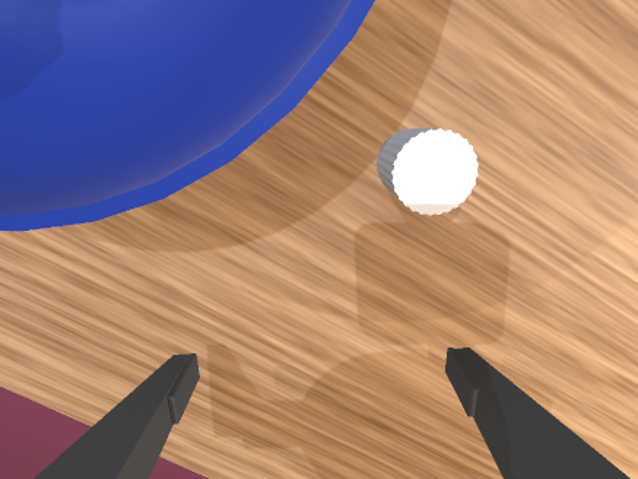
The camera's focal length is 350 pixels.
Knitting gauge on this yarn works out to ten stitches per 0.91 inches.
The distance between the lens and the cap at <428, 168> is 3.1 inches.
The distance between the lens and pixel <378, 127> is 4 inches.
